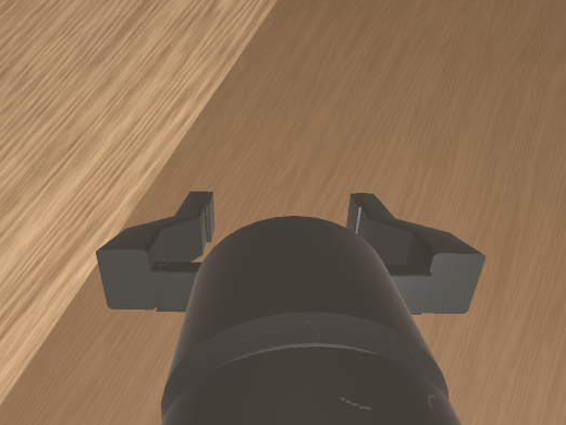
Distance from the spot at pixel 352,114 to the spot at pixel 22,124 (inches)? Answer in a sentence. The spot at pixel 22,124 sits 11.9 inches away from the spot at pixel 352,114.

Measured in 3D, the distance from the spot at pixel 22,124 to the spot at pixel 352,114 is 11.9 inches.

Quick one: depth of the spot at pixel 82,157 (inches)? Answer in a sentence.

The camera depth at the spot at pixel 82,157 is 11.5 inches.

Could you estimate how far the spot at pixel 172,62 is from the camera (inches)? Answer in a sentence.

Relative to the camera, the spot at pixel 172,62 sits at a depth of 12.7 inches.

